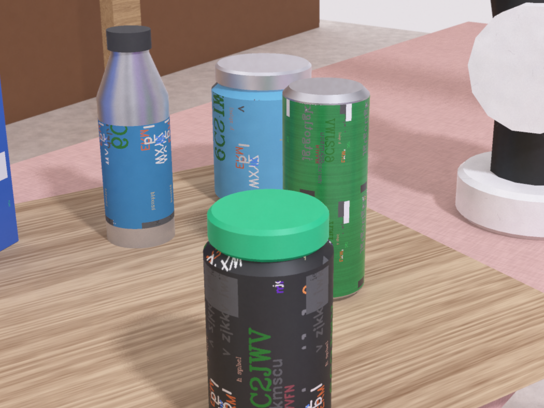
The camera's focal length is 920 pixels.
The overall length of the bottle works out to 16 cm.
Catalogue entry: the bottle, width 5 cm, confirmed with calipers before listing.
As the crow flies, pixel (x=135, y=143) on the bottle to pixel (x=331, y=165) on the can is 16 cm.
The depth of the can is 57 cm.
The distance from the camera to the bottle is 66 cm.
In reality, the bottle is 5 cm wide.
